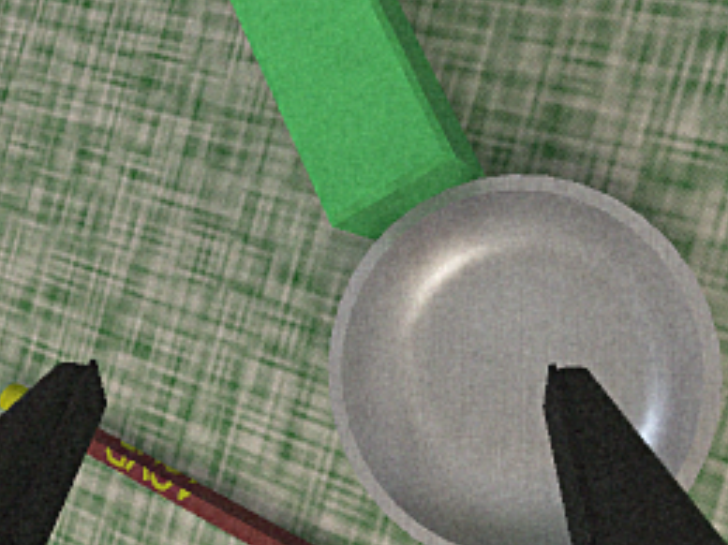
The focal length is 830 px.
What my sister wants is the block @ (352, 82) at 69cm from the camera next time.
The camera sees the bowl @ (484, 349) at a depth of 17cm.
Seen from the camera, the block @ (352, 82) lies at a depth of 16cm.
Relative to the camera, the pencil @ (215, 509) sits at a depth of 19cm.
